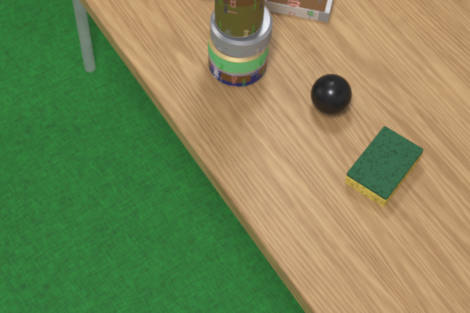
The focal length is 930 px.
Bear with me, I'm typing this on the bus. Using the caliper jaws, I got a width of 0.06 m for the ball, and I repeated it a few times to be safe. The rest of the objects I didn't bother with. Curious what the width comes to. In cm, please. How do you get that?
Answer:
Physical span ~ 6.0 cm (from the question)
So the width is 6.0 cm.
